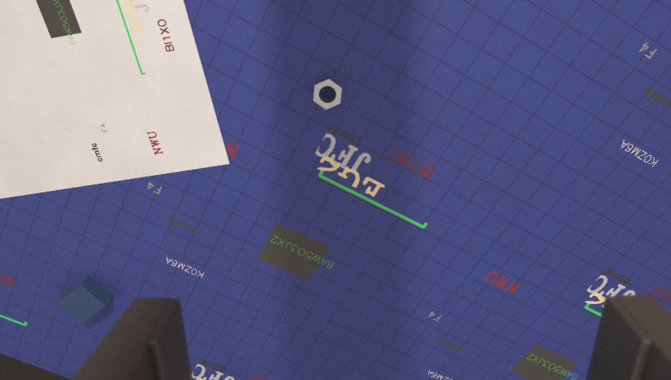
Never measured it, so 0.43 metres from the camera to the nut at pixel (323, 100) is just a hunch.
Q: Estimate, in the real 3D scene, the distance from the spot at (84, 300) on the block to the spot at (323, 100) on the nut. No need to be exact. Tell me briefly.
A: Roughly 0.27 metres.
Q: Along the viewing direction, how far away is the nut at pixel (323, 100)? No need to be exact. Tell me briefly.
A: It's about 0.35 metres away.
